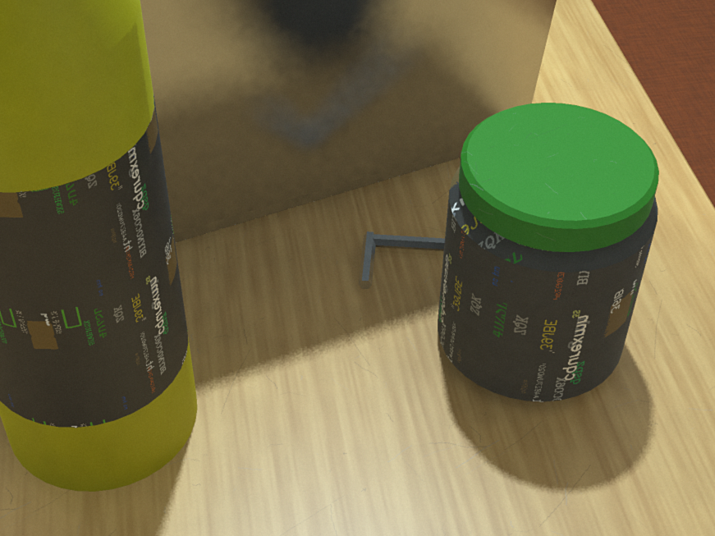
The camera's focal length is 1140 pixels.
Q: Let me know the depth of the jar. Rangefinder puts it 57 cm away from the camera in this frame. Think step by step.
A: Depth ≈ 57.0 cm (from the question)
There's nothing to calculate: the depth is 57.0 cm.
